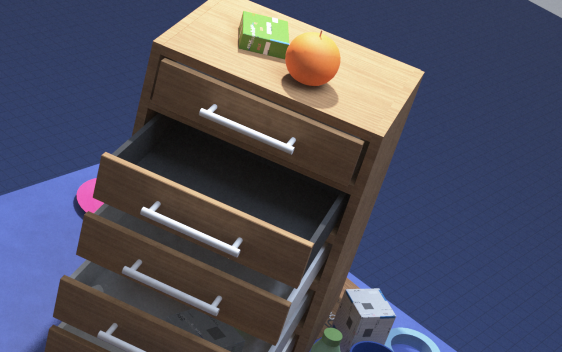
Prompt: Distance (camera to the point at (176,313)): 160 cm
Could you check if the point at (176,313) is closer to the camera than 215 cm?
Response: yes

